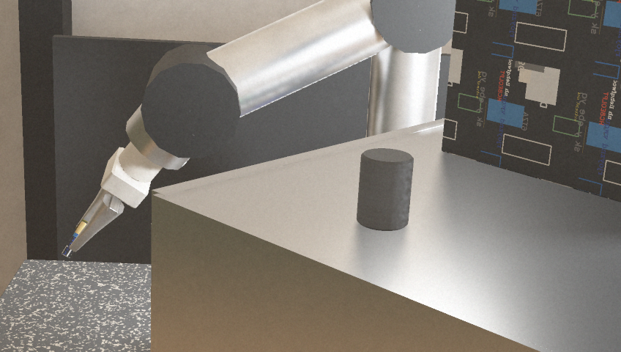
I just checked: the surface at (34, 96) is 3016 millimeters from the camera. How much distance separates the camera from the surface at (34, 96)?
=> 3016 millimeters
